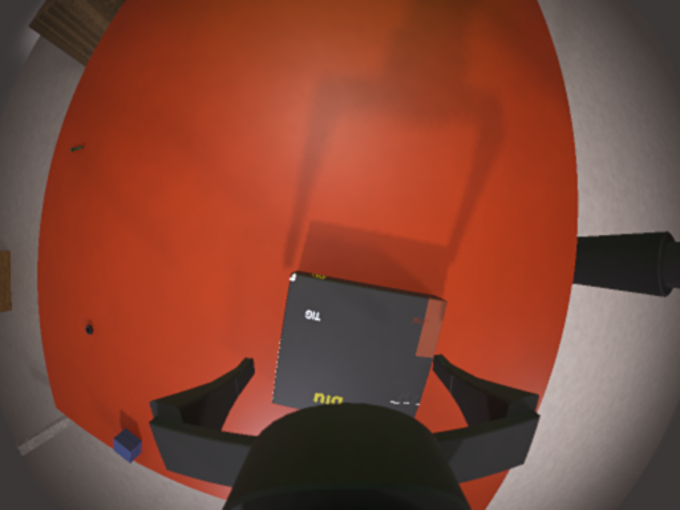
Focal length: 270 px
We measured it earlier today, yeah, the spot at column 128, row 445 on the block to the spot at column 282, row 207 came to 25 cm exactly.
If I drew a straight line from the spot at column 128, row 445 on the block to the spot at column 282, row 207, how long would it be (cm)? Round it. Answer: 25 cm
